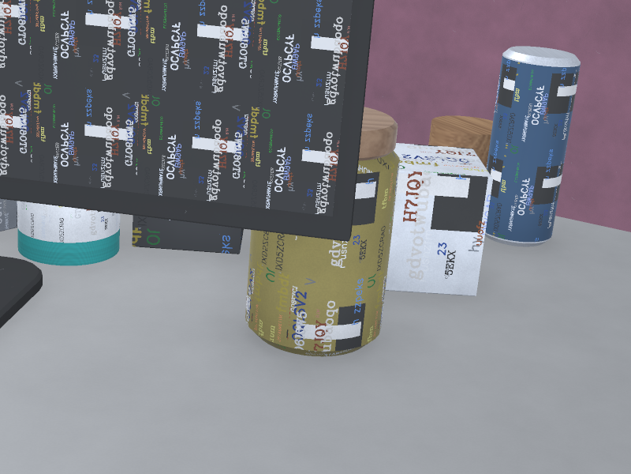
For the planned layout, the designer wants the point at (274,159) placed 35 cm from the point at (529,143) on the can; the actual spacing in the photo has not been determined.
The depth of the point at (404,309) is 61.8 cm.
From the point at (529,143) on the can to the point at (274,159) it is 28.3 cm.
